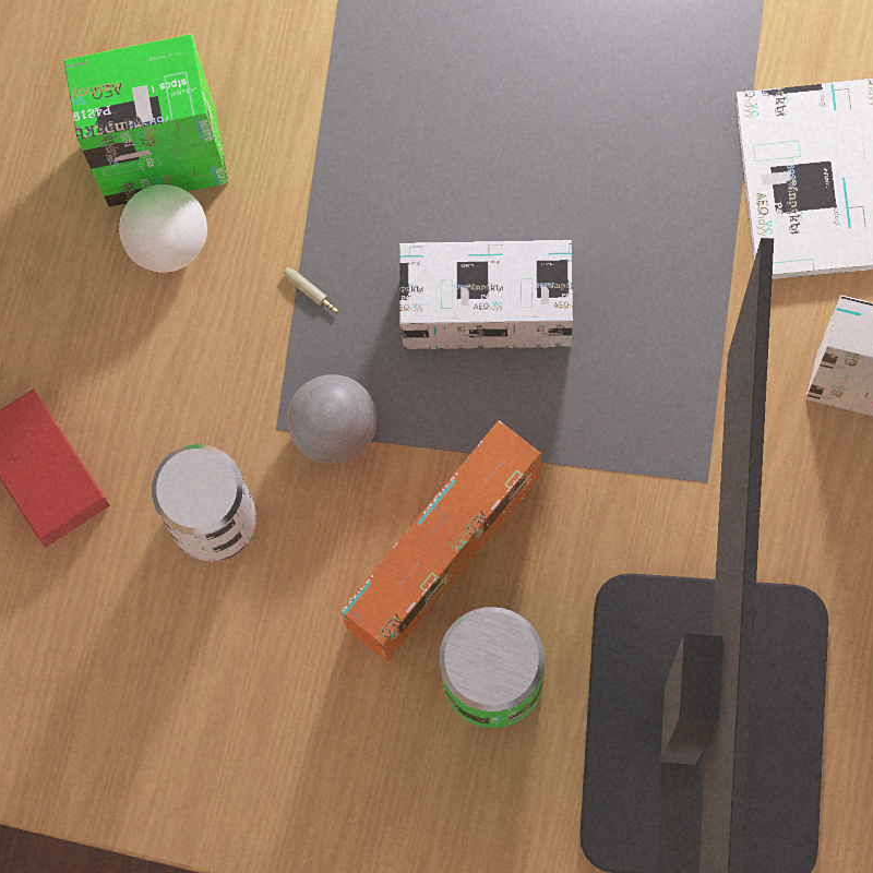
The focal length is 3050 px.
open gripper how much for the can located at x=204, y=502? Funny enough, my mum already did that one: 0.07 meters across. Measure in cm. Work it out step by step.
Actual size ≈ 7.0 cm (from the question)
So the width is 7.0 cm.
